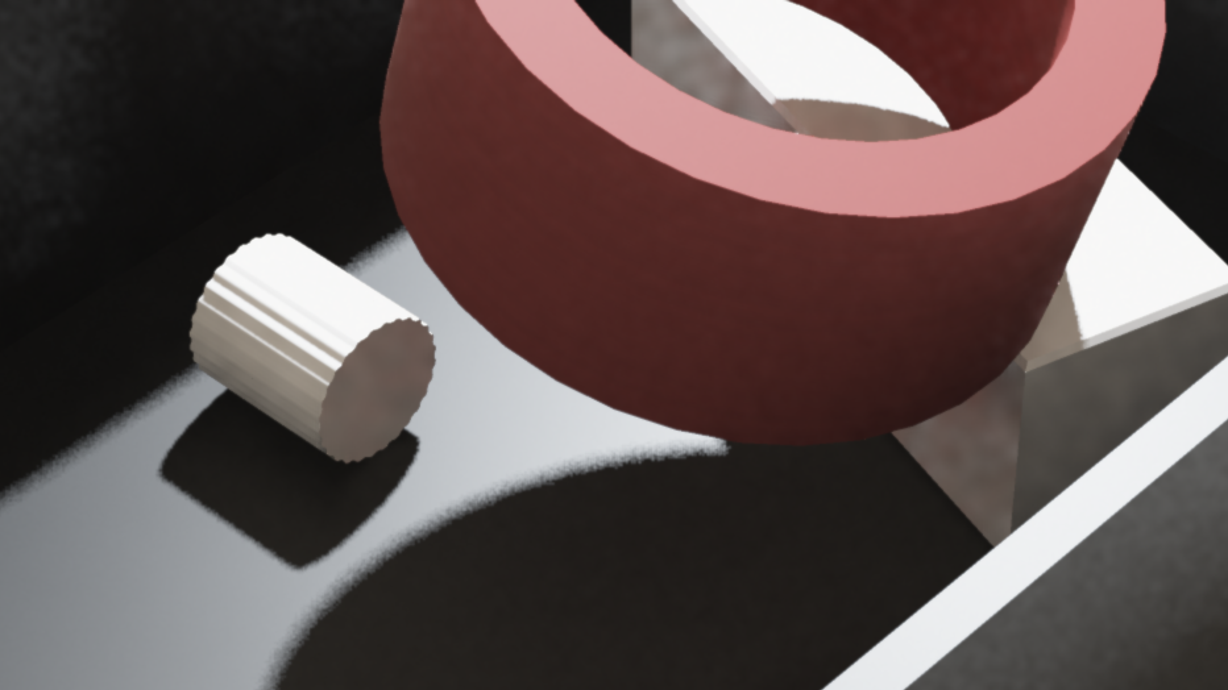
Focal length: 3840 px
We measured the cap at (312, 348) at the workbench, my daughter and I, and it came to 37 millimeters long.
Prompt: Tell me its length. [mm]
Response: 37 millimeters.

